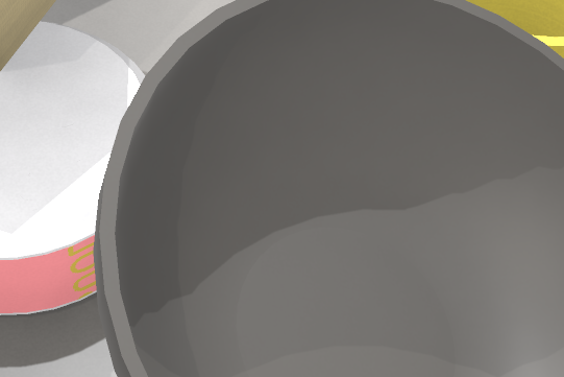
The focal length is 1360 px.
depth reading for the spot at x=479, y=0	40.7 centimetres
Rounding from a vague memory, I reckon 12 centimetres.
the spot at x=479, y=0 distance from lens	40.7 centimetres
